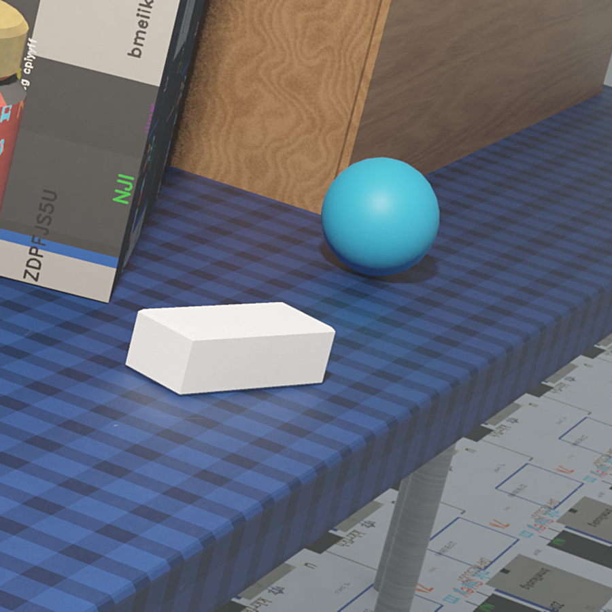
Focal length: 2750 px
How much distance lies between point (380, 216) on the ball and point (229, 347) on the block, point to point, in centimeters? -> approx 18.5 centimeters
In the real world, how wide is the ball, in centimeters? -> roughly 4.5 centimeters
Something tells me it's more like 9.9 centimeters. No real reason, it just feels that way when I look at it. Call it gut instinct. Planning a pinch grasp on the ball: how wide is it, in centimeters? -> It measures about 4.5 centimeters.
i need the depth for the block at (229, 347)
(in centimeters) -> Estimated at 87.4 centimeters.
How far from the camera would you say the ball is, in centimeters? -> 104.3 centimeters from the camera.
